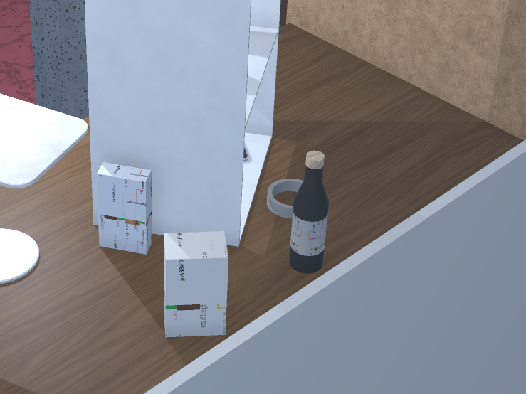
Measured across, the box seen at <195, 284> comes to 0.1 meters.
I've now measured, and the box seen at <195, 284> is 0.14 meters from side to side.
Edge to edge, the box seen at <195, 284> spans 0.14 meters.
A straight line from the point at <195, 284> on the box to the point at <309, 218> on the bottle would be 0.35 meters long.
